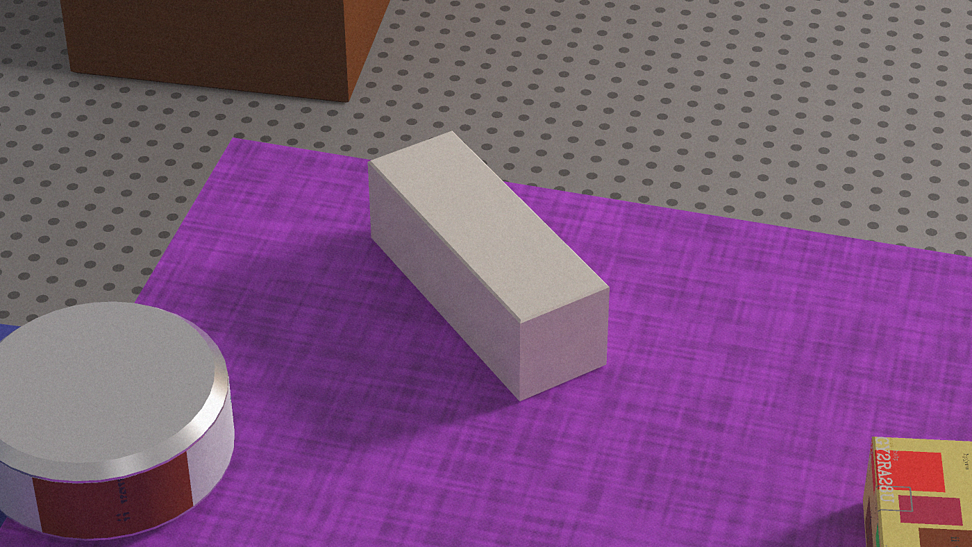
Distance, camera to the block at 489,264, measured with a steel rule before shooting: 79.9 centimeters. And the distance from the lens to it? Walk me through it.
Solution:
Distance = 79.9 cm (from the question)
So the depth is 79.9 cm.
